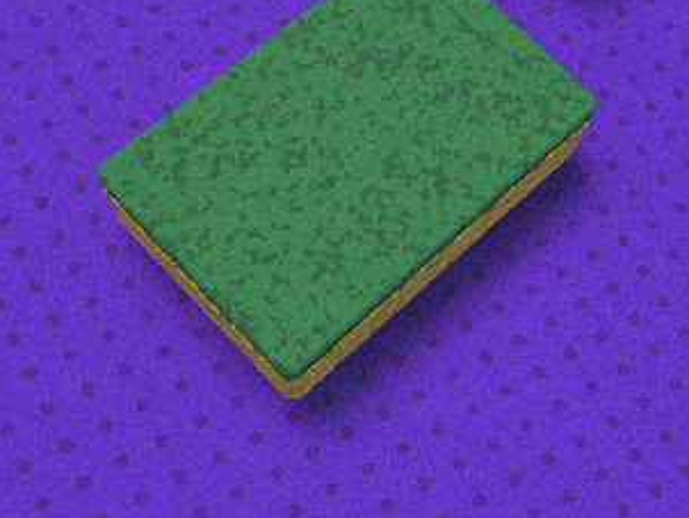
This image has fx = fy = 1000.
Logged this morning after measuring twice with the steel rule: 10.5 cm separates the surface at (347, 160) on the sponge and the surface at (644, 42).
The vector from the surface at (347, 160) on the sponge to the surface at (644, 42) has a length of 10.5 cm.
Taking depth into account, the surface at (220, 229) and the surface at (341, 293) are 3.1 cm apart.
